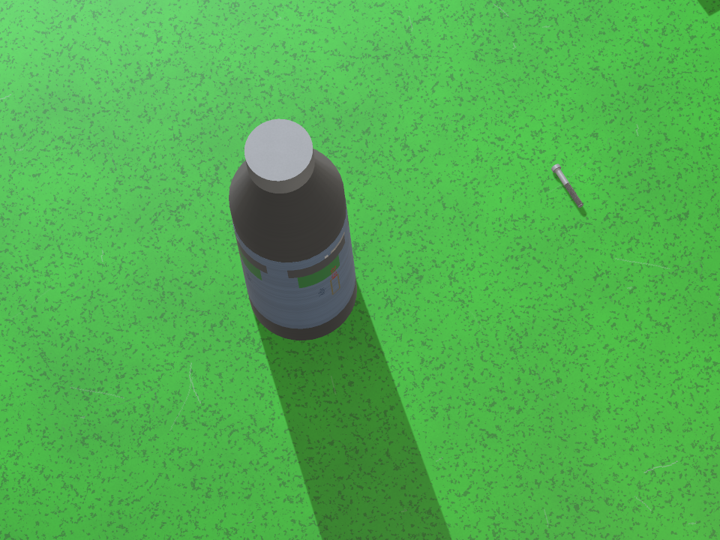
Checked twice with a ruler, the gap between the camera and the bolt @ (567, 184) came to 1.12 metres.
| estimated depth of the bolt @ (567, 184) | 1.12 metres. |
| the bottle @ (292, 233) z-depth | 1.03 metres. |
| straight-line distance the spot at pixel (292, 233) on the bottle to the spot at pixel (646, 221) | 0.15 metres. |
